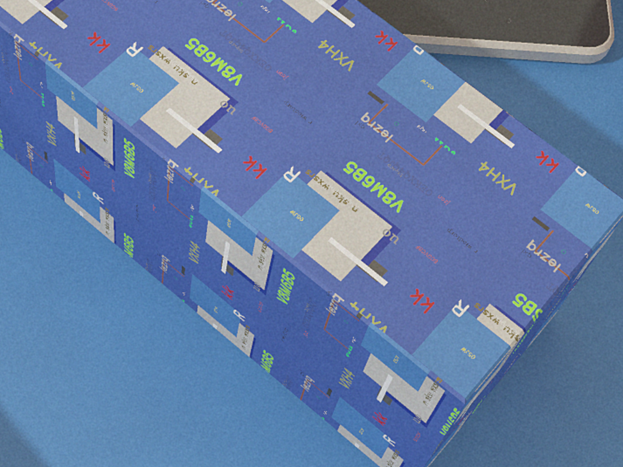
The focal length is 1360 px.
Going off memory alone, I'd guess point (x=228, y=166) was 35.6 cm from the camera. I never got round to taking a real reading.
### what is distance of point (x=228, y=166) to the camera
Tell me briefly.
It's 33.9 cm away.

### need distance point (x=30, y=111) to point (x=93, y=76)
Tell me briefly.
Somewhere around 3.9 cm.

